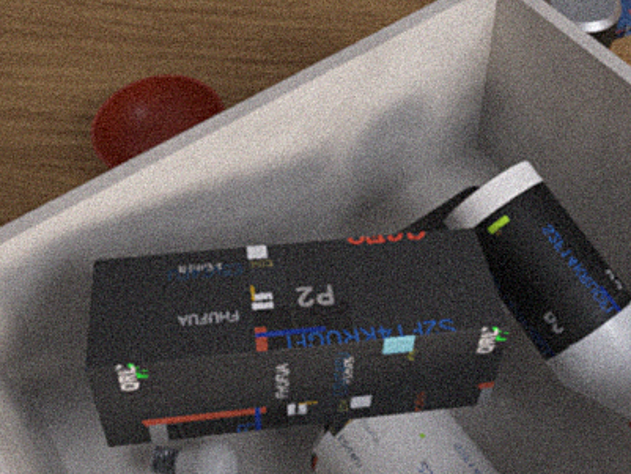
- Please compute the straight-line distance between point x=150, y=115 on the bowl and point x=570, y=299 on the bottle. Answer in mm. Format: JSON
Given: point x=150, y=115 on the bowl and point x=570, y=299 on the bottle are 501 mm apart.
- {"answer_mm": 501}
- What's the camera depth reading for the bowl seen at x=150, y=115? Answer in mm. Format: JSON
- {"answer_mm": 884}
